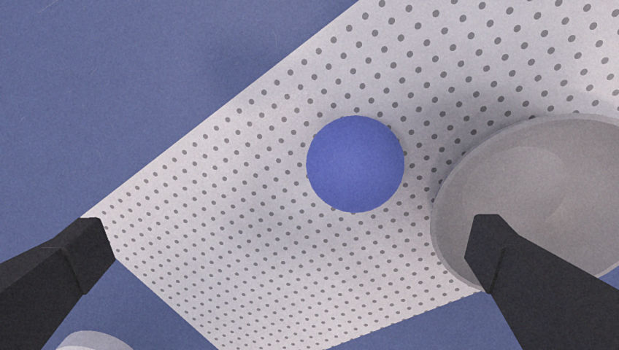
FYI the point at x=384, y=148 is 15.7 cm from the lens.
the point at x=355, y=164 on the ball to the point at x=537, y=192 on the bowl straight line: 13.8 cm.
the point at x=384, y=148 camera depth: 15.7 cm.
